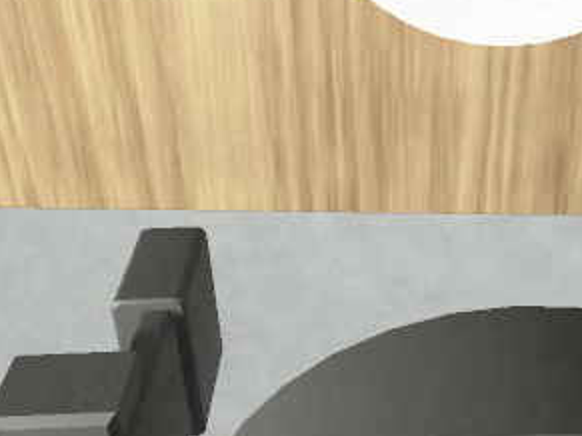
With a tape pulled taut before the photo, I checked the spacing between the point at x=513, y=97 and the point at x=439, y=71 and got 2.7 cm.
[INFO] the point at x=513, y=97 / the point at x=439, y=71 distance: 2.7 cm
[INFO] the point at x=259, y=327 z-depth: 109.6 cm
